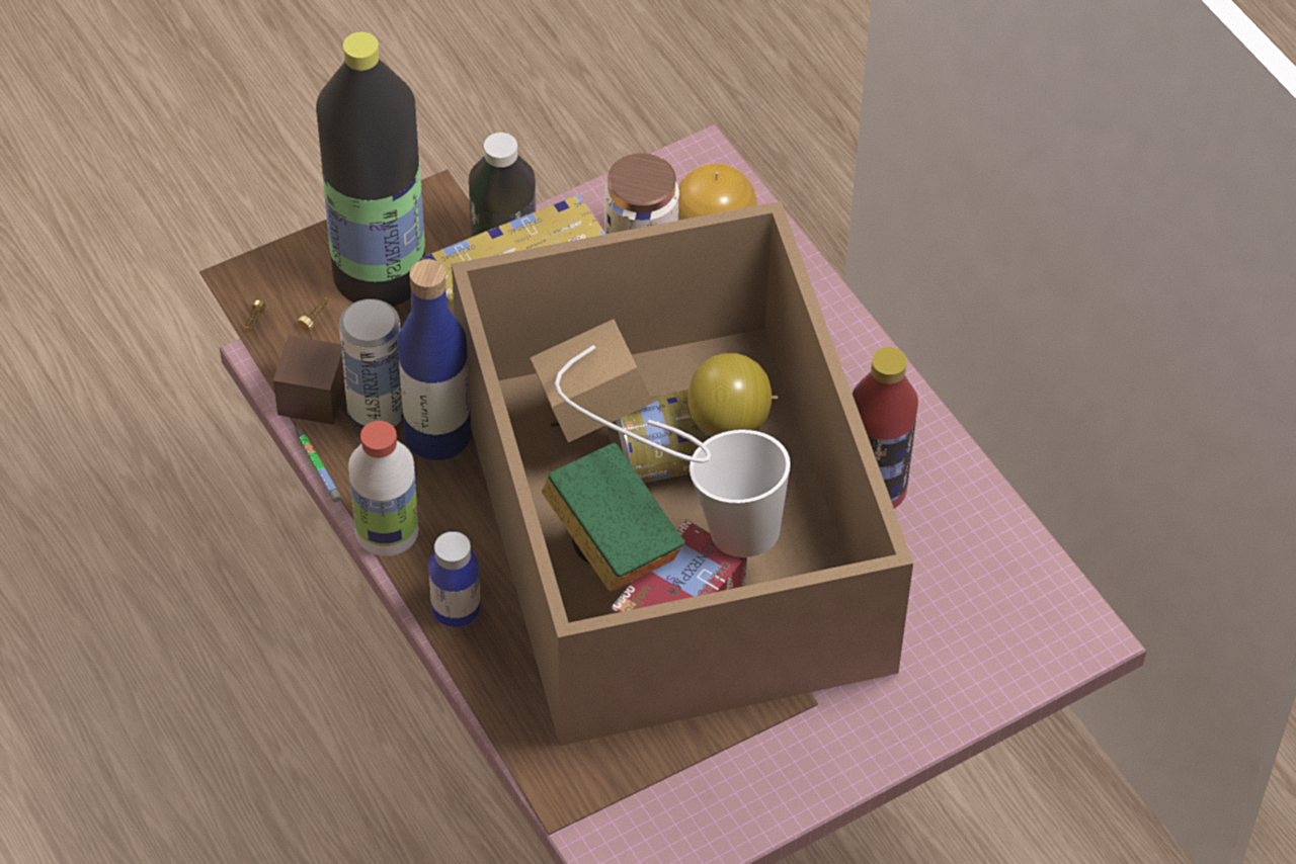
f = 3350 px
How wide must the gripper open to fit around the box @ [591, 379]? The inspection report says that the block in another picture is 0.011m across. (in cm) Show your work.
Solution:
Depth ≈ 291.7 cm
Endpoints: (549, 399), (633, 361)
Size in the image = sqrt((633 - 549)^2 + (399 - 361)^2) = 92 px
Actual size = depth * size in the image / focal length = 291.7 * 92 / 3350 = 8.0 cm
